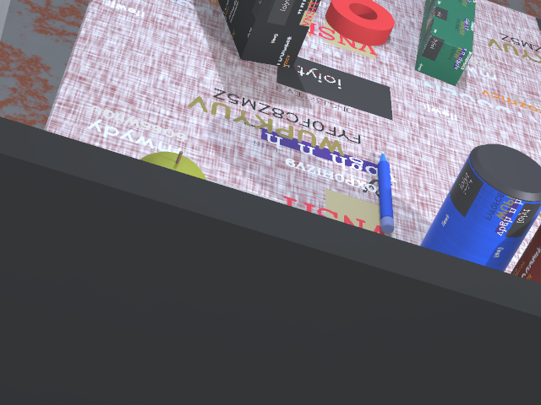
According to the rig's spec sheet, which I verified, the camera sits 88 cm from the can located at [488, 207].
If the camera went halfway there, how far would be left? Going by the figure you gave, it's 44 cm.
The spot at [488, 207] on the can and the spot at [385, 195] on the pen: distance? Straight line: 15 cm.
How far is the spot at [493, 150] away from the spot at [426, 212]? Straight line: 15 cm.
